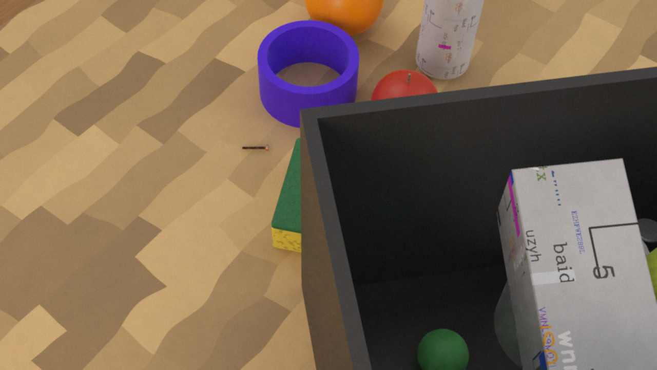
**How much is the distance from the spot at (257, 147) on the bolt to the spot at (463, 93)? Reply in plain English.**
11.3 in

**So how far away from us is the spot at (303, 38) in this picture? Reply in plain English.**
The camera is 30.3 in from the spot at (303, 38).

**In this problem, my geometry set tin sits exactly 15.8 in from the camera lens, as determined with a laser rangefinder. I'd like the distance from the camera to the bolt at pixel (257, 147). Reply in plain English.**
Estimated at 28.7 in.

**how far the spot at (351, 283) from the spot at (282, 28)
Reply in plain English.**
Approximately 15.9 in.

